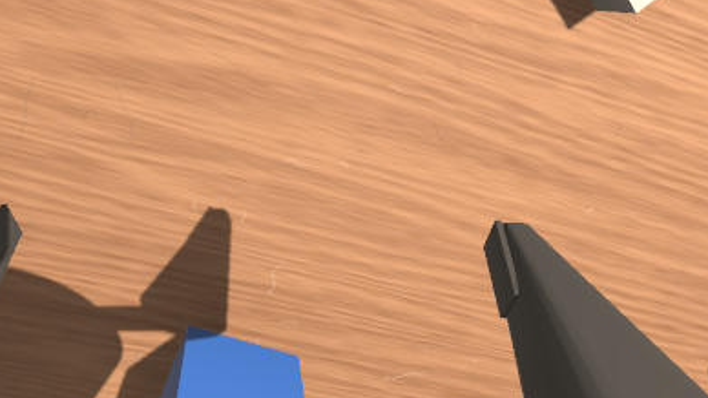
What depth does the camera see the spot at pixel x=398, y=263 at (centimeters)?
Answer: 25.7 centimetres
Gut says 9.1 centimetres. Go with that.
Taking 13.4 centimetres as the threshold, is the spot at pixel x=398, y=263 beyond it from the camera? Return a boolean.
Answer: True
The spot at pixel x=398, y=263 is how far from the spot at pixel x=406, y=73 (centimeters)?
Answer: 8.5 centimetres
